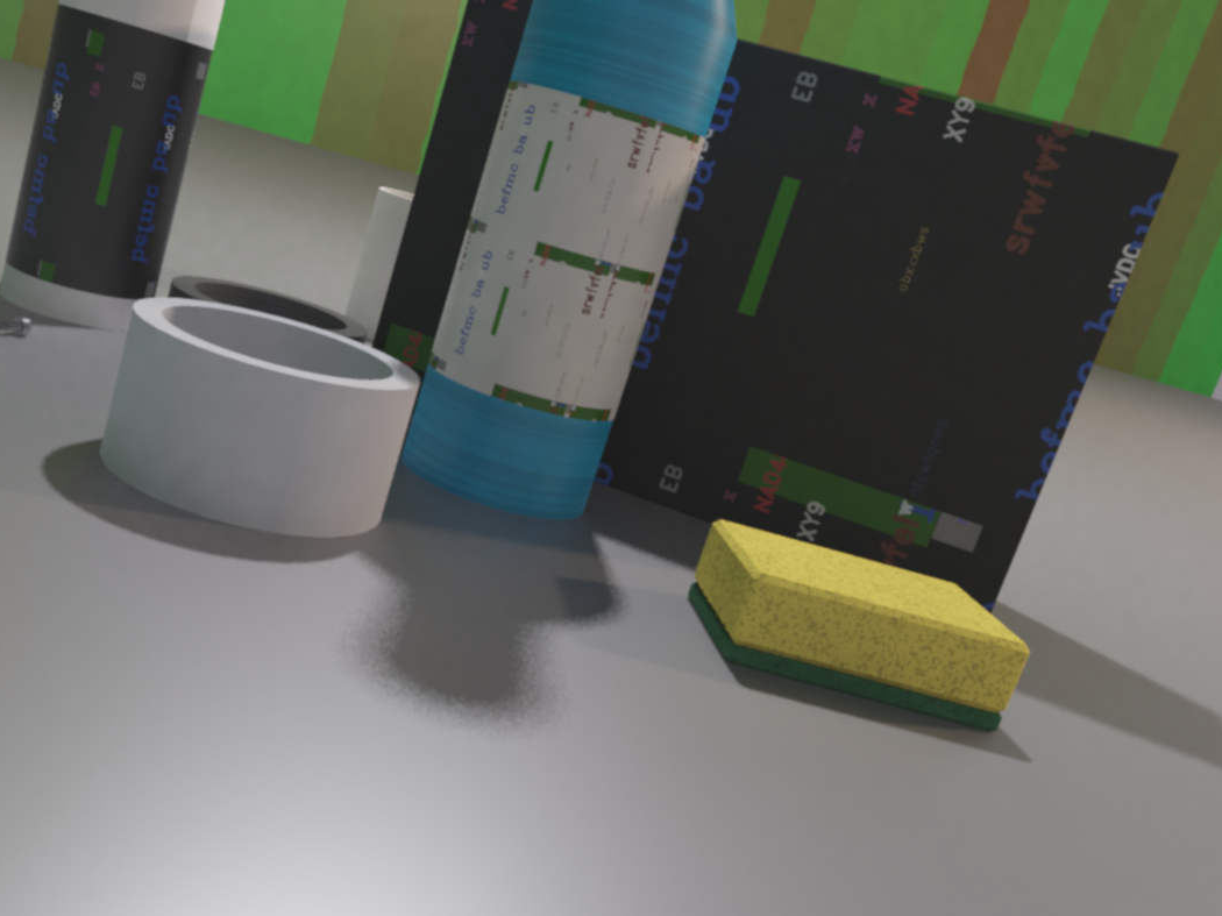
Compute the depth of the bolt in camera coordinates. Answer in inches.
20.9
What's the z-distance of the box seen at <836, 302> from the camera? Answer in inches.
21.1
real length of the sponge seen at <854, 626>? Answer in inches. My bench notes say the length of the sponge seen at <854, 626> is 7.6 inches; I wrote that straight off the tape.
7.6
